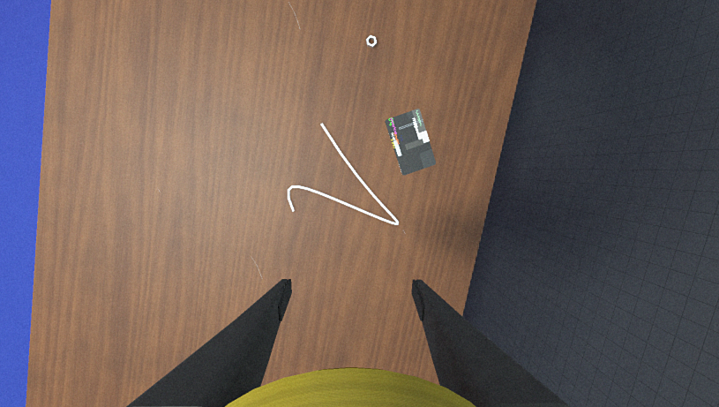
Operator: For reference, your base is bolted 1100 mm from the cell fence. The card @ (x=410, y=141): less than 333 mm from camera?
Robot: no
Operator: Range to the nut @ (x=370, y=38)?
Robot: 394 mm
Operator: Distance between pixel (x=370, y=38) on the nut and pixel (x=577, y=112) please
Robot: 569 mm
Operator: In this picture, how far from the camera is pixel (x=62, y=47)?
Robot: 377 mm
